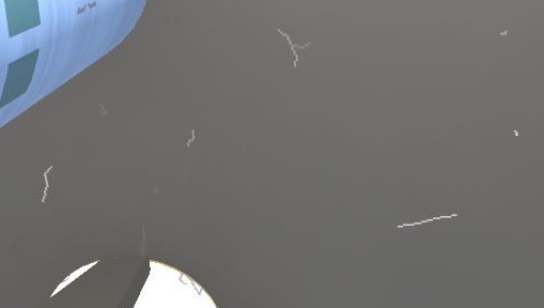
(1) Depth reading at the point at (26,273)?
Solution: Somewhere near 182 mm.
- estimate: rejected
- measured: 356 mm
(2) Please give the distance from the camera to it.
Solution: It's 356 mm away.
